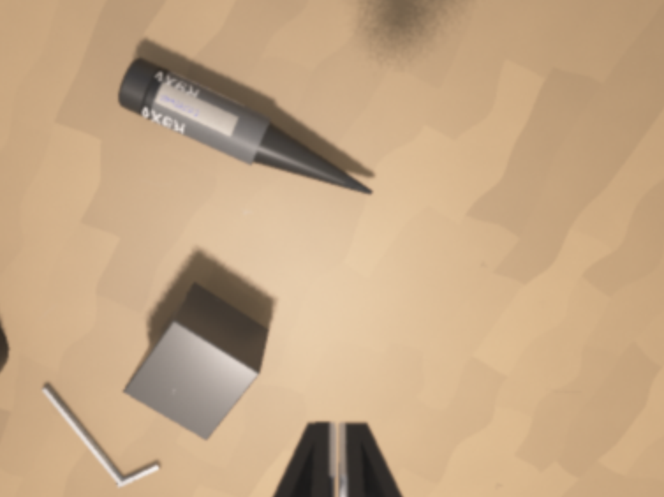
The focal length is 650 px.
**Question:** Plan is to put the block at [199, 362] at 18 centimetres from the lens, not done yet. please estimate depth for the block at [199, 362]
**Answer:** Approximately 22.7 centimetres.

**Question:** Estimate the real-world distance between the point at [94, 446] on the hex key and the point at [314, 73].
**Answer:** They're about 18.3 centimetres apart.

